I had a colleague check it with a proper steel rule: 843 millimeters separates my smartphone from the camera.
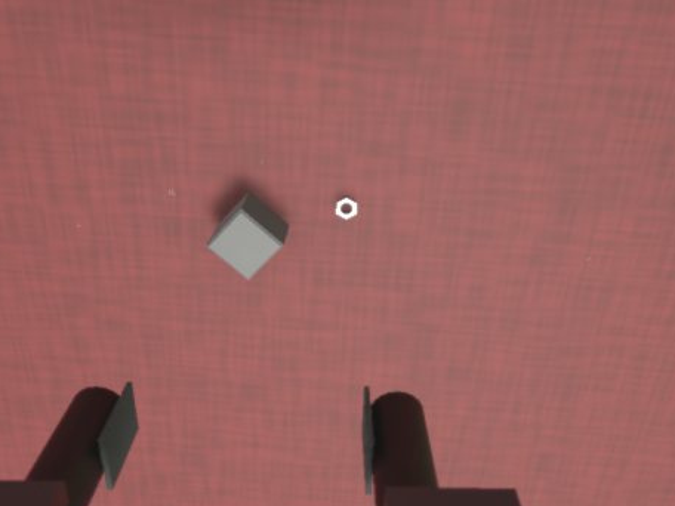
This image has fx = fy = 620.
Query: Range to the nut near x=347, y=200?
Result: Maybe 319 millimeters.
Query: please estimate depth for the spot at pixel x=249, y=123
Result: Close to 309 millimeters.
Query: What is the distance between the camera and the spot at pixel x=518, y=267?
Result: 337 millimeters from the camera.
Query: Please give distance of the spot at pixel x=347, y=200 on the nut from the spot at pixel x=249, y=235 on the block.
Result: Around 53 millimeters.
